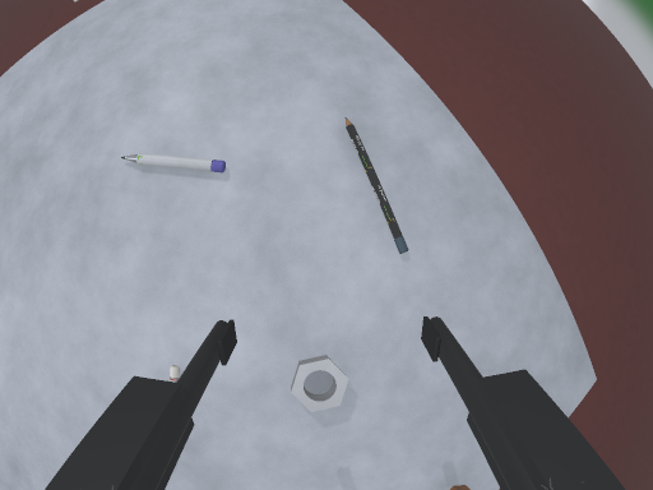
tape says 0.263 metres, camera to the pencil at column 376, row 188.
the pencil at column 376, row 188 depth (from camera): 0.263 metres
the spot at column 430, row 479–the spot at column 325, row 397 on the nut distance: 0.139 metres
